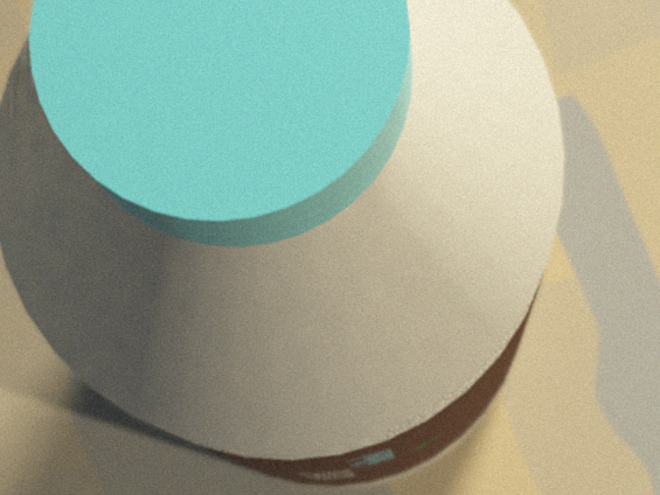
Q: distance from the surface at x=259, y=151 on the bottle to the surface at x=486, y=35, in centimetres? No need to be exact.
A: 5
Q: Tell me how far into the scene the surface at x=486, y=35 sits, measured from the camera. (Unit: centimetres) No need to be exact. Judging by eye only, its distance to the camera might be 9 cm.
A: 19
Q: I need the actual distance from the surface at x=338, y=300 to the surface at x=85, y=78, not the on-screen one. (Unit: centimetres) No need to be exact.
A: 4
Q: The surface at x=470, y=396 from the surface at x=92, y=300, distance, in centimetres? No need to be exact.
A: 6
